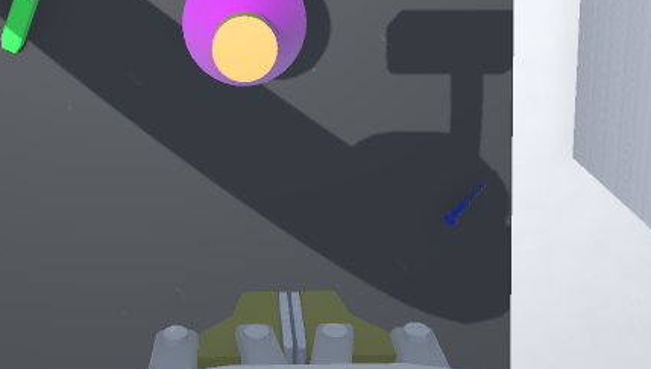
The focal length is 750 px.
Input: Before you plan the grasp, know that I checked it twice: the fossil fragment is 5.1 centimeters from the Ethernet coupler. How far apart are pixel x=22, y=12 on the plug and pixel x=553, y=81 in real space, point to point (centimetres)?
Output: 101 centimeters
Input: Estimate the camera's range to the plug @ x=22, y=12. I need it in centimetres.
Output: 50 centimeters
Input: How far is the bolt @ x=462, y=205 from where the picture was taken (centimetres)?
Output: 60 centimeters
